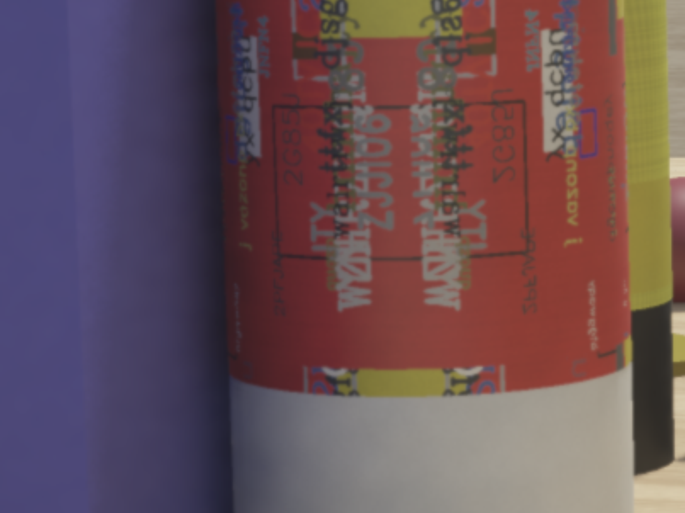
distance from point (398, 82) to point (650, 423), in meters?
Approx. 0.163 m

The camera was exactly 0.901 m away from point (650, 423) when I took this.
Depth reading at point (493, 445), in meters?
Approx. 0.782 m

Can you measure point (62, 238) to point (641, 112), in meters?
Approx. 0.222 m

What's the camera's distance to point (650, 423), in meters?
0.901 m

